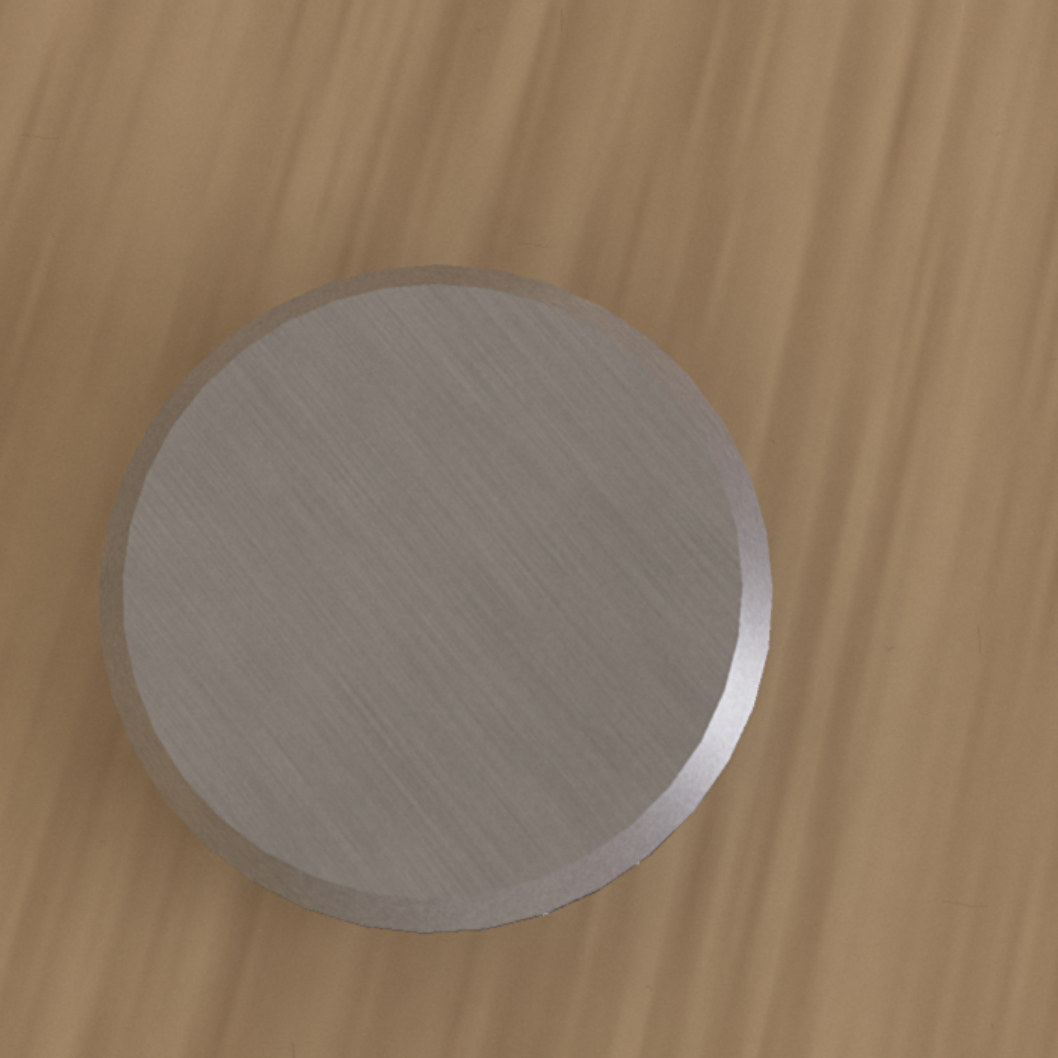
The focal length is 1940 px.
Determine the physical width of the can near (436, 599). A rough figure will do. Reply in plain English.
The can near (436, 599) measures 8 centimeters across.

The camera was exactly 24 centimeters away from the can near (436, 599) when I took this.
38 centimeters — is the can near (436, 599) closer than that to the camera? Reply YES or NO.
YES

